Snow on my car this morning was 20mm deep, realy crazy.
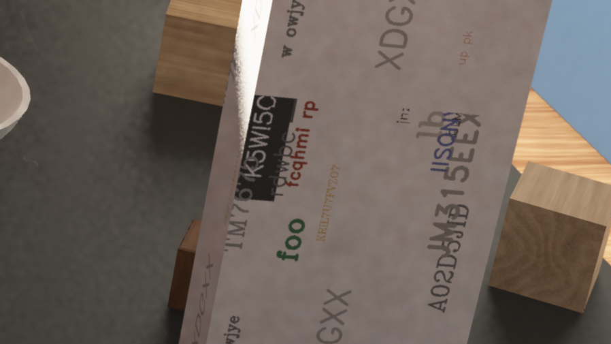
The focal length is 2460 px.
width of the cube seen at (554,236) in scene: 40mm
